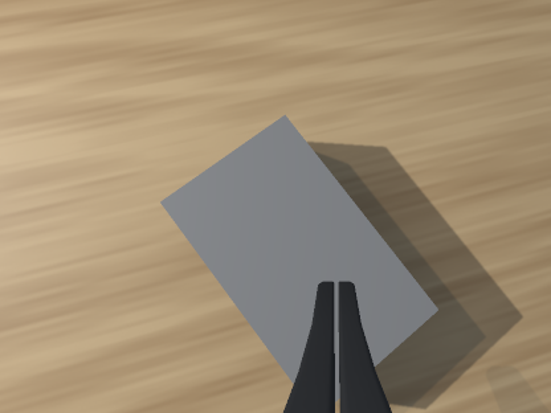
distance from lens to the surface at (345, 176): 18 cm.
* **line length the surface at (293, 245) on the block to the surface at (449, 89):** 10 cm.
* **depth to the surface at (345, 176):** 18 cm.
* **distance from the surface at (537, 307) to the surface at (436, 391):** 5 cm.
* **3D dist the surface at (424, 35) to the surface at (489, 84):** 3 cm.
